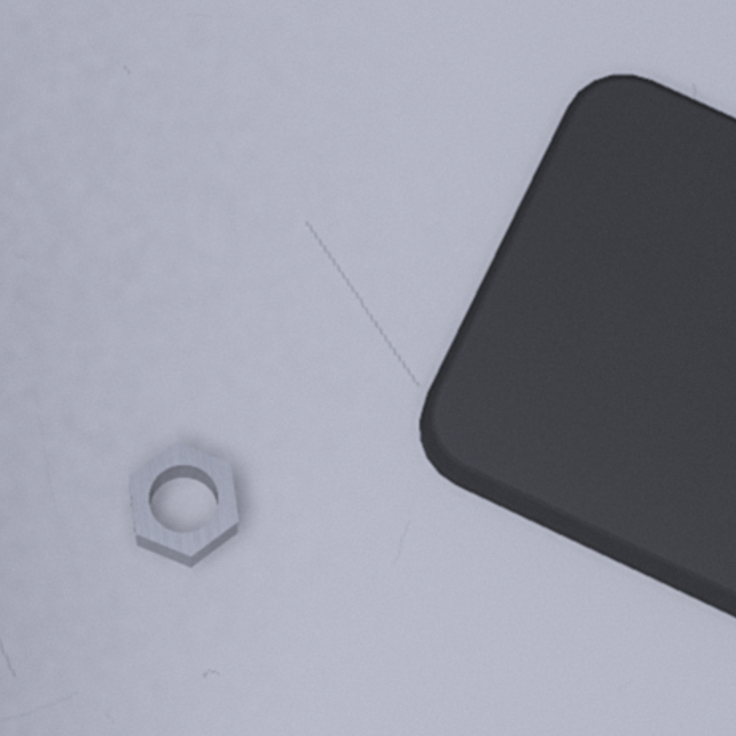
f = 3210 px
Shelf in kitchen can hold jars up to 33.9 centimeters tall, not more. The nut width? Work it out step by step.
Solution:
Distance ≈ 49.7 cm
Endpoints: (132, 510), (235, 497)
Apparent span = √((235 − 132)² + (510 − 497)²) = 104 px
True span = distance × apparent span / focal length = 49.7 × 104 / 3210 = 1.6 cm
